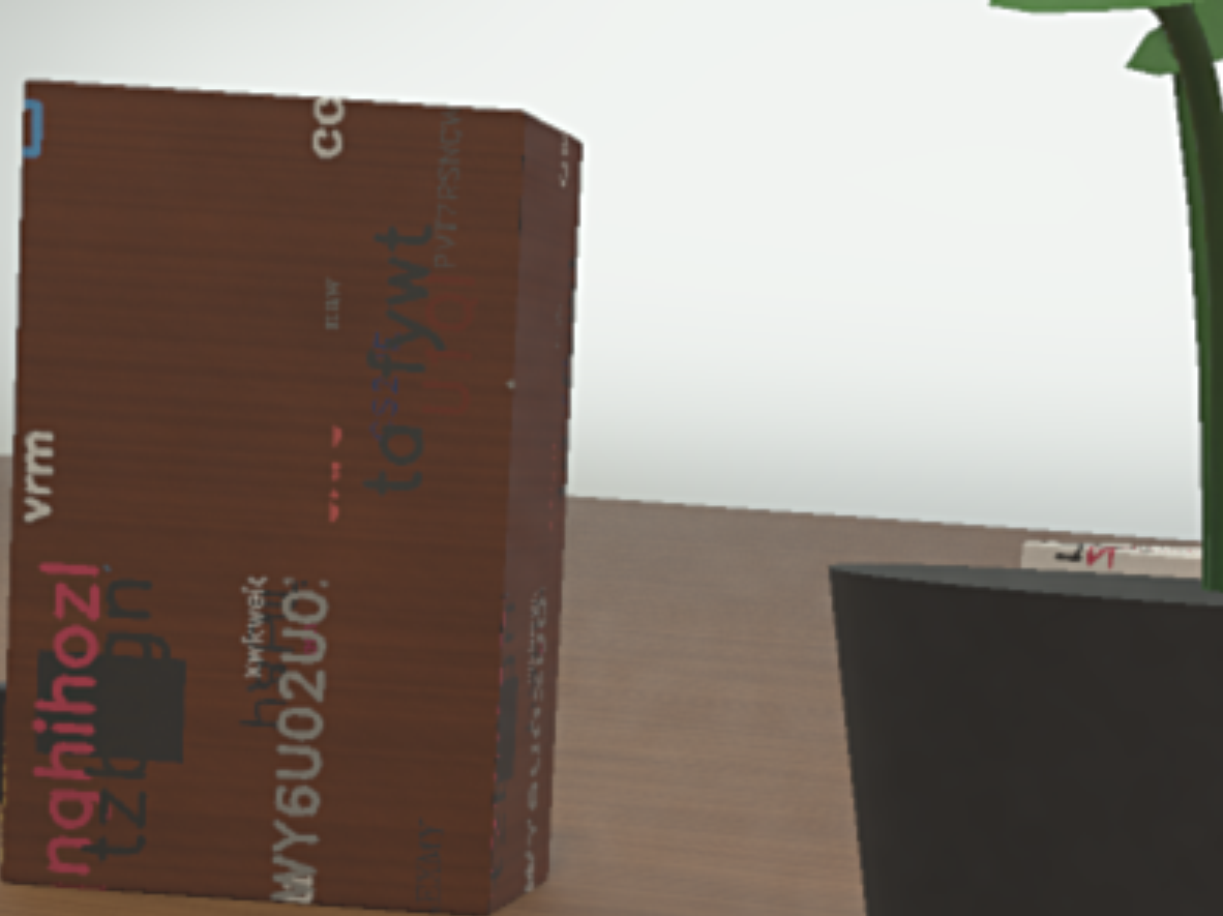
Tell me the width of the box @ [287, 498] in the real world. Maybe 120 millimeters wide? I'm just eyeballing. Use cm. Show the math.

Depth ≈ 75.9 cm
Edges: (13, 486), (562, 512)
Size in the image = sqrt((562 - 13)^2 + (512 - 486)^2) = 550 px
Focal length ≈ 3660 px
Physical size = depth * size in the image / focal length = 75.9 * 550 / 3660 = 11.4 cm
